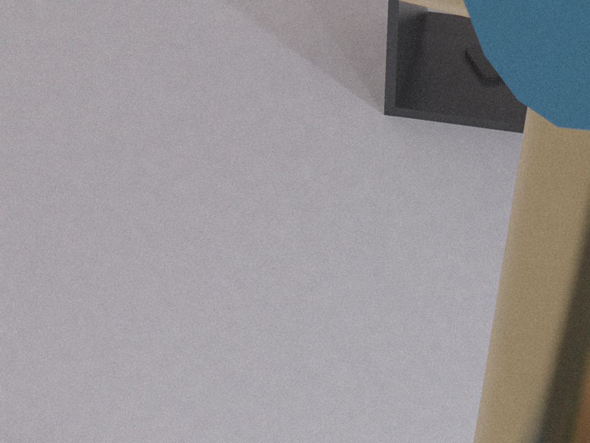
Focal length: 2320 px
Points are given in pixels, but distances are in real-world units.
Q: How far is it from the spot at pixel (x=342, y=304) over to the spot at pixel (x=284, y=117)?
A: 15 inches
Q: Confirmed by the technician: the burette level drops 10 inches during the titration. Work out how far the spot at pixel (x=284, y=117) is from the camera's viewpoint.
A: 114 inches
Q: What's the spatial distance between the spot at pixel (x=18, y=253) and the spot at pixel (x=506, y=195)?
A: 23 inches
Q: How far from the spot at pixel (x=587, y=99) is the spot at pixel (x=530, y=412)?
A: 7 inches
